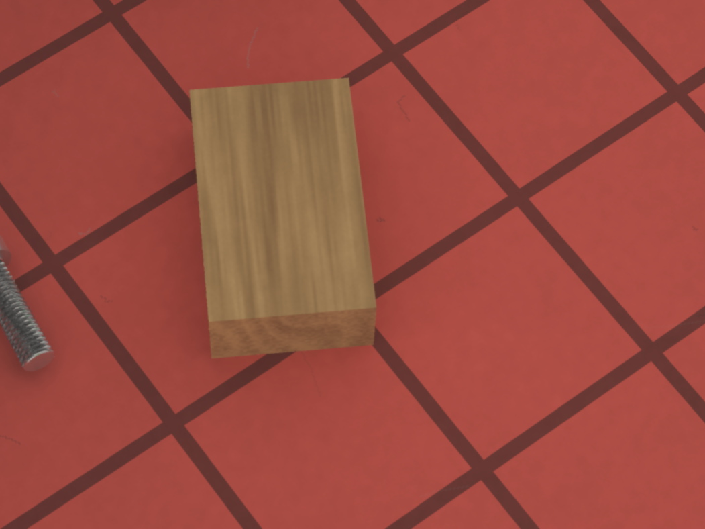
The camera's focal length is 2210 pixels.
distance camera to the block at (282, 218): 20 inches
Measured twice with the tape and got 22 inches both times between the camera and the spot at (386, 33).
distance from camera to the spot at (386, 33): 22 inches
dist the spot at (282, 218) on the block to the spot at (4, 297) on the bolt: 2.6 inches
